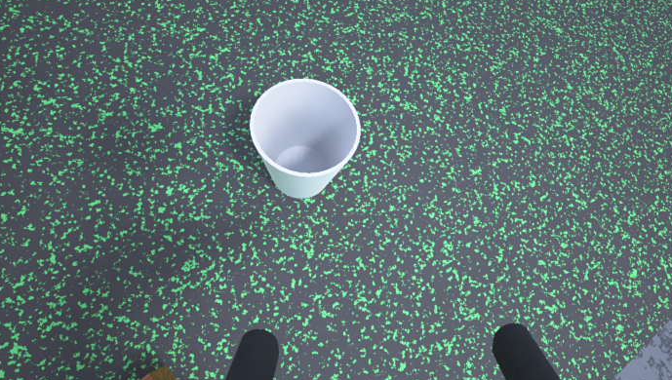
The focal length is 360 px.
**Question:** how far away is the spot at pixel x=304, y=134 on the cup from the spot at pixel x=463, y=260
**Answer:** Estimated: 23 cm.

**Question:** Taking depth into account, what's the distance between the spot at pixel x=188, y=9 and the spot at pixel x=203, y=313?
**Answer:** Somewhere around 36 cm.

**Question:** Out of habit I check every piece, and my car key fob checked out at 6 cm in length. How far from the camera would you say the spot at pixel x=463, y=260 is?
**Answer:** That's 40 cm.

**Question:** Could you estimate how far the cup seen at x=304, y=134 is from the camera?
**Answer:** 39 cm or so.

